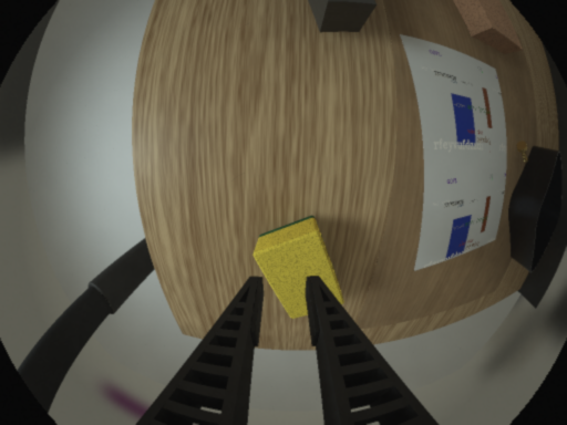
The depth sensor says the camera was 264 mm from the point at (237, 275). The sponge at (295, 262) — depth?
Depth: 197 mm.
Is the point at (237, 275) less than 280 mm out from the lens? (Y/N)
Y
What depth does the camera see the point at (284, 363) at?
It's 1829 mm away.
